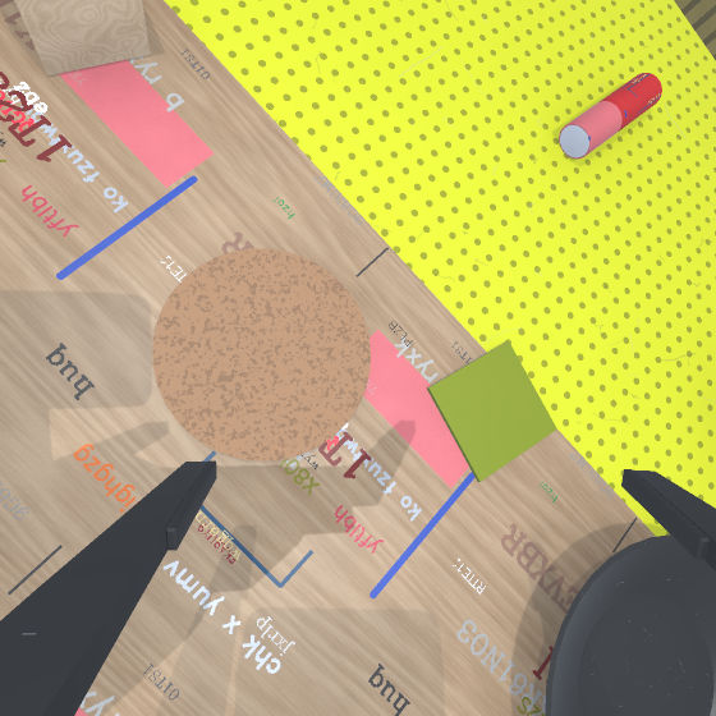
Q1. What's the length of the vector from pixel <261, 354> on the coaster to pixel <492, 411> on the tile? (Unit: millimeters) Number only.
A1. 119

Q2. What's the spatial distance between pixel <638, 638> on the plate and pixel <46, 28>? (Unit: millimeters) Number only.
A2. 389

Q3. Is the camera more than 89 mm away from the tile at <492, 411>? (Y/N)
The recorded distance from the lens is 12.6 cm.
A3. Y

